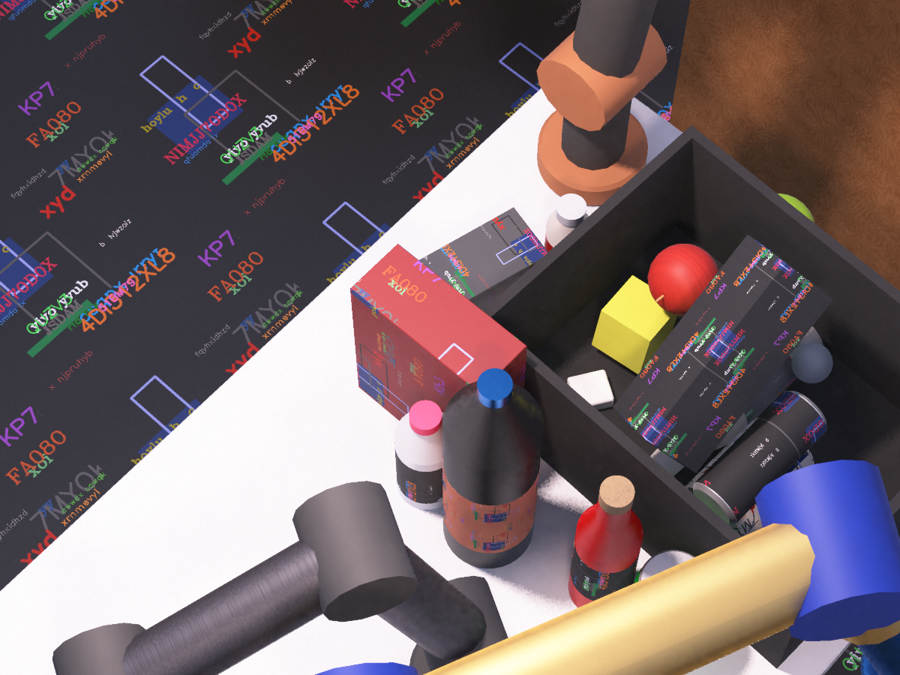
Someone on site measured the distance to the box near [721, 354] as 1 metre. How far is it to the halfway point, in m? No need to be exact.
0.5
